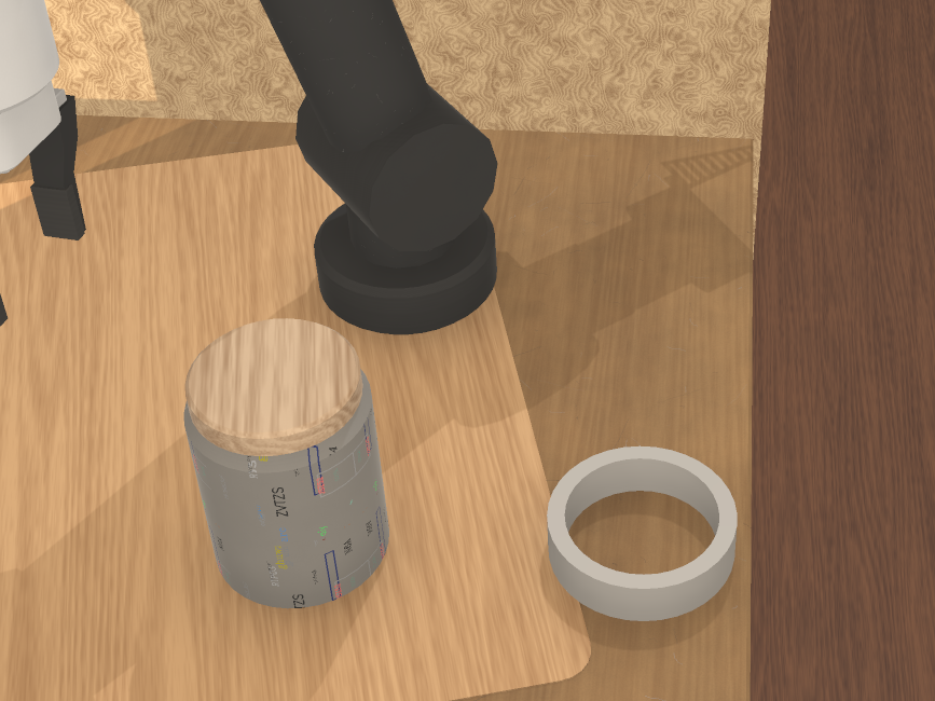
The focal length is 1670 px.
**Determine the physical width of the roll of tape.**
Around 9.1 cm

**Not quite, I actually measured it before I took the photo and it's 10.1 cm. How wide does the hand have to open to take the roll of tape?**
10.1 cm

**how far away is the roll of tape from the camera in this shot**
Around 87.1 cm

